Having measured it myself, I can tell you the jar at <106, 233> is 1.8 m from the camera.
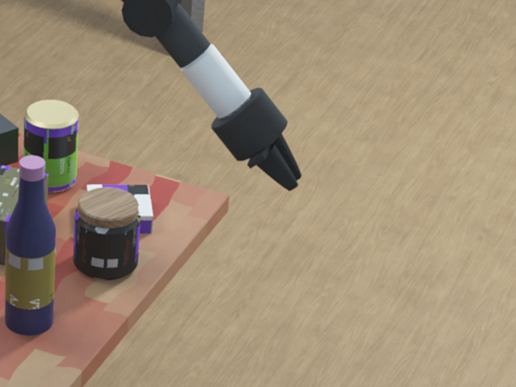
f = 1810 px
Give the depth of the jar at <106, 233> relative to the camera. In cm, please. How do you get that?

Depth ≈ 180.0 cm (your figure)
No estimate is needed, so the answer is 180.0 cm.
